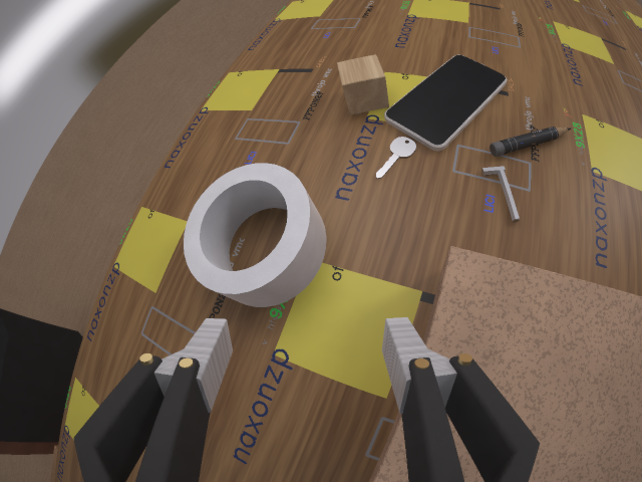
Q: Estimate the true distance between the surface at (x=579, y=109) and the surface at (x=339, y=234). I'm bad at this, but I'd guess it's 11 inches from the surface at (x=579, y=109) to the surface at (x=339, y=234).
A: 12.3 inches
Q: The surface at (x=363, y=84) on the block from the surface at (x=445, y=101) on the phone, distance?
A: 3.4 inches
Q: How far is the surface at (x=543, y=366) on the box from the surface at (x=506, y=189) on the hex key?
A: 5.9 inches
